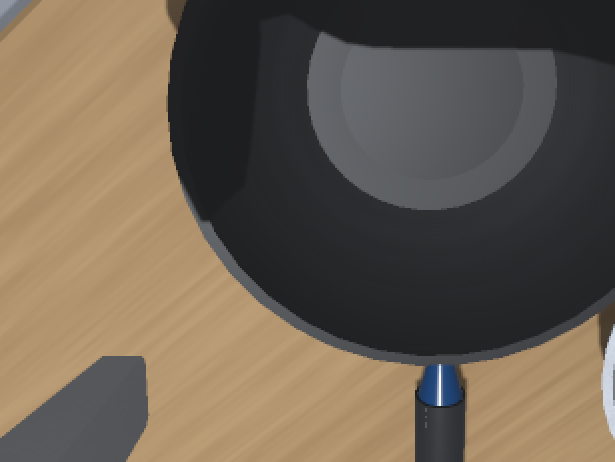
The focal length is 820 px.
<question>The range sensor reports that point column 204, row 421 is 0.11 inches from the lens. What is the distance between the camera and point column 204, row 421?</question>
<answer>About 10.7 inches, going by the photo. Is 0.11 inches a typo?</answer>
